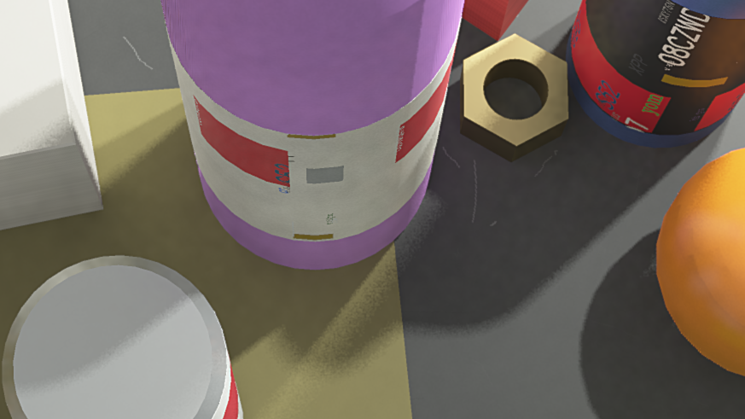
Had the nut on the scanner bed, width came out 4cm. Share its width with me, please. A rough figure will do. 4cm
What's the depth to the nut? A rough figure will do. 66cm
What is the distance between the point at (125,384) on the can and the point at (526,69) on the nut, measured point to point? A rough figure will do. 23cm
